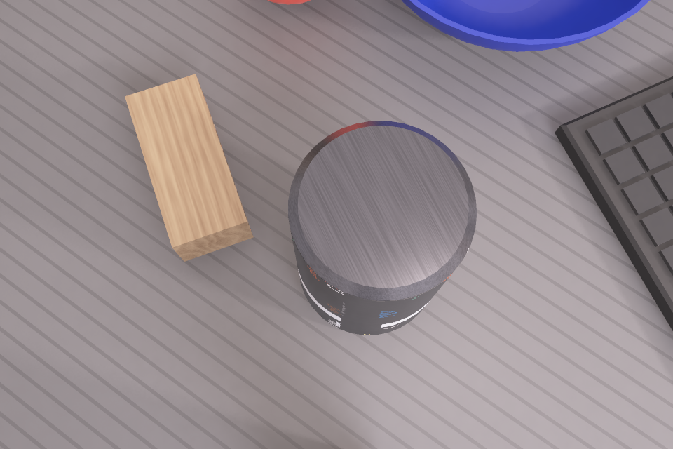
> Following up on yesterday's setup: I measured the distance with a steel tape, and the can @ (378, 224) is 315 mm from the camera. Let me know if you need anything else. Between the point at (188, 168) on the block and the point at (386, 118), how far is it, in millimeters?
146 mm
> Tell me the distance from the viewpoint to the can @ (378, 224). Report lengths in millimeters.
315 mm
